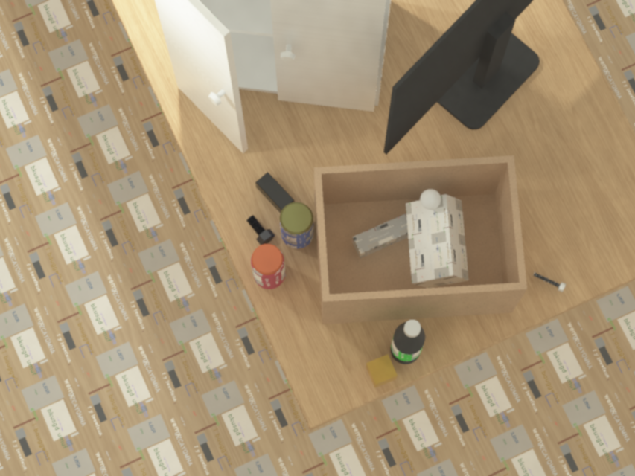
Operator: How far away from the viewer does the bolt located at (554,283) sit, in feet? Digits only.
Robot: 9.7
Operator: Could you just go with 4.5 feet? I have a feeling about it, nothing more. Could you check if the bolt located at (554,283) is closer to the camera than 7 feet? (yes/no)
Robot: No
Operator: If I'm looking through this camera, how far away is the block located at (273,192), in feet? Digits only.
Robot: 9.8
